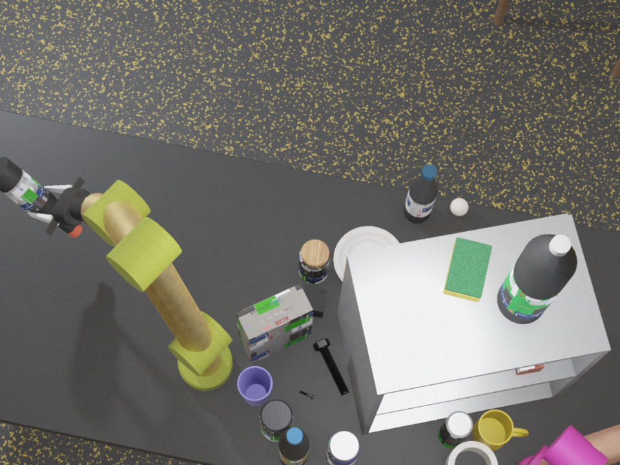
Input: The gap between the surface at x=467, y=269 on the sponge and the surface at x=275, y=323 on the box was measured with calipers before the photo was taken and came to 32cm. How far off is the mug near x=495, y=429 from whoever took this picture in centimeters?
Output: 181cm
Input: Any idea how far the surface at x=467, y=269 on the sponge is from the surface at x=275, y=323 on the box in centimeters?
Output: 32cm
